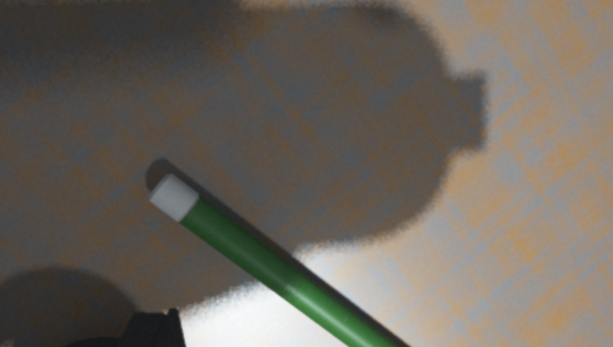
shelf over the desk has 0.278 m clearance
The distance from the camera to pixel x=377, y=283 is 0.191 m.
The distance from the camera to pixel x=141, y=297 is 0.184 m.
